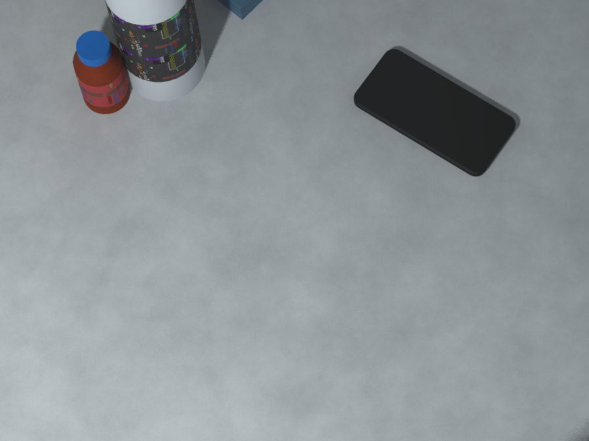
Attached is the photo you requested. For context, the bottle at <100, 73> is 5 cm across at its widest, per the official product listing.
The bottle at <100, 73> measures 5 cm across.
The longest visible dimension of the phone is 17 cm.
